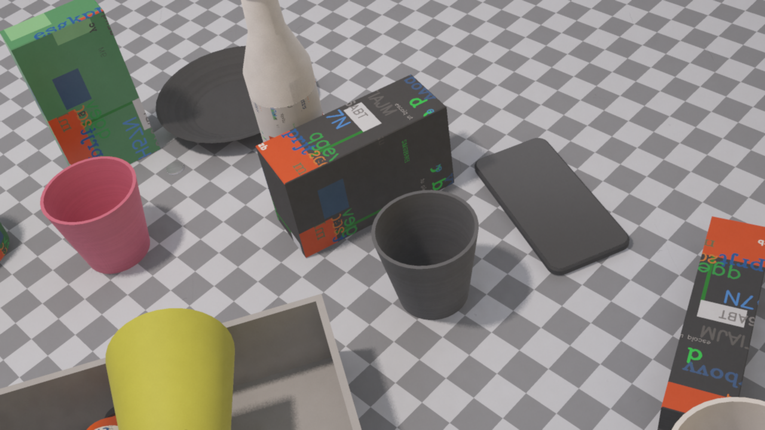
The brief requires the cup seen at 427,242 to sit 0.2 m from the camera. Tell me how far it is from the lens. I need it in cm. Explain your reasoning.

Real span ~ 7.9 cm
Opposite edges: (387, 273), (477, 231)
Span in pixels = sqrt((477 - 387)**2 + (273 - 231)**2) = 99 px
Focal length ~ 900 px
Depth = focal length * real span / span in pixels = 900 * 7.9 / 99 = 71.8 cm
